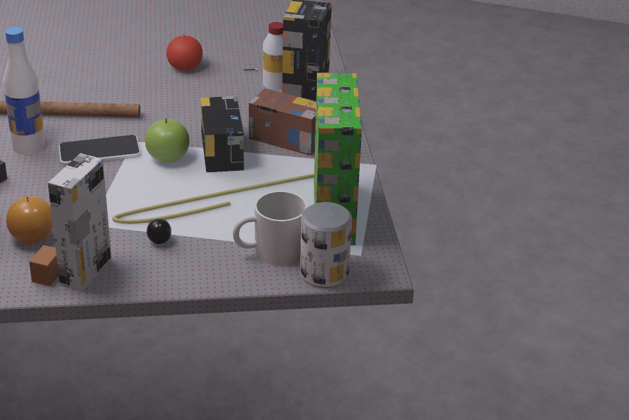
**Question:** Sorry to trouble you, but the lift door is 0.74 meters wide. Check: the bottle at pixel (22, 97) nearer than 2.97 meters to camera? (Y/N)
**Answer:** Y

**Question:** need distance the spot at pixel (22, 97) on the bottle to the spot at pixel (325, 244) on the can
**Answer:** around 0.63 meters

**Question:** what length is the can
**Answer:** around 0.13 meters

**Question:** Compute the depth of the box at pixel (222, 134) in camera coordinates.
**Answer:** around 1.92 meters

